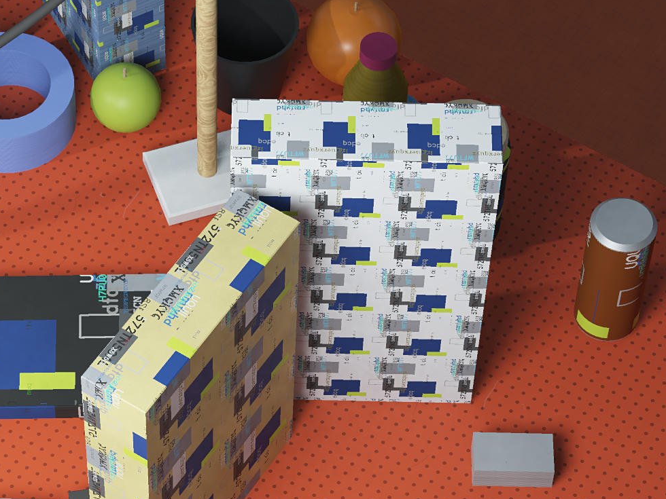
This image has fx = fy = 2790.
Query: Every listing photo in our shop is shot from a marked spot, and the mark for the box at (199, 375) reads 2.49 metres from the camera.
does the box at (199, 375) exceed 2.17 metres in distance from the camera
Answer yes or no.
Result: Yes.
